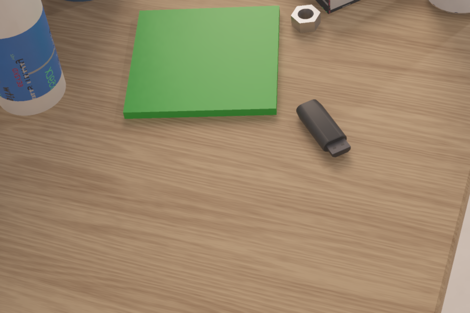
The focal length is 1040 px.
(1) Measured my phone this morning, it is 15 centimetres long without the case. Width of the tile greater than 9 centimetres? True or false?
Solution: true
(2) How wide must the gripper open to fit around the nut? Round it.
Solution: It measures about 2 centimetres.
